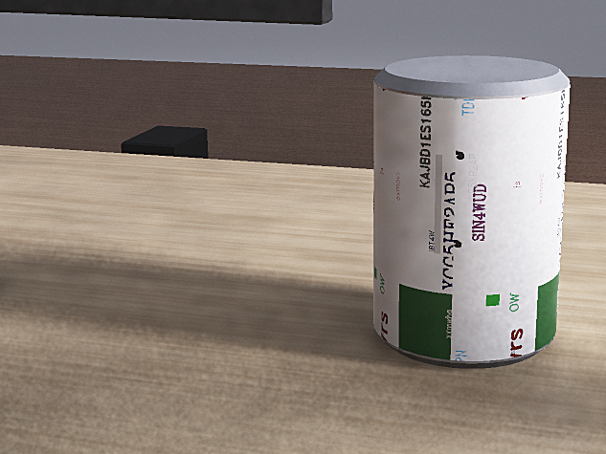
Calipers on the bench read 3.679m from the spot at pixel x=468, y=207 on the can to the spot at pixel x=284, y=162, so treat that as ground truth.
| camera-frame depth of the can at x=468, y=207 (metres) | 0.497 |
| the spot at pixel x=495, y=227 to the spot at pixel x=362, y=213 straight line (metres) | 0.287 |
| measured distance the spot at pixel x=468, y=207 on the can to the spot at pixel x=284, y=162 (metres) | 3.679 |
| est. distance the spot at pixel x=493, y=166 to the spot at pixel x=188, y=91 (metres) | 5.281 |
